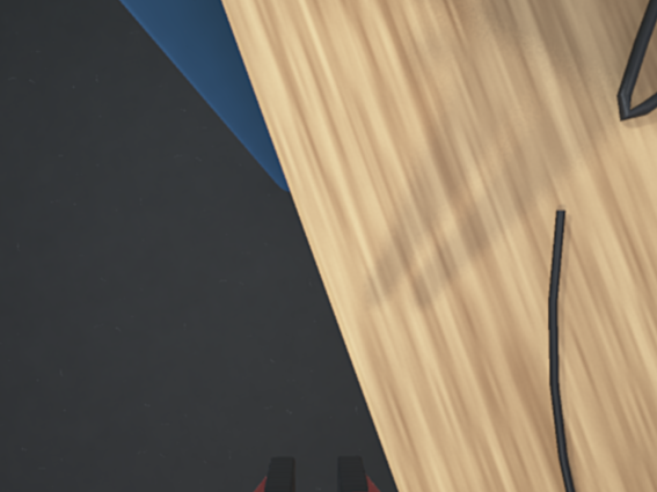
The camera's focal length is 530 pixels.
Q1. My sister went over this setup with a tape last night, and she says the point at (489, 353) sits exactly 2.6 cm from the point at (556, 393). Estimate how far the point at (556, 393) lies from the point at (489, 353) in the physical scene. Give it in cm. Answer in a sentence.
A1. The answer is 2.6 cm.

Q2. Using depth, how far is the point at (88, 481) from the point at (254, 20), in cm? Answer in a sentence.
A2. I get 110.3 cm.

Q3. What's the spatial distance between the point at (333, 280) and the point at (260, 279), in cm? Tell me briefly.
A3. 86.6 cm

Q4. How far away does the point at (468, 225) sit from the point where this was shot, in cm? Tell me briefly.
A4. Depth: 19.2 cm.

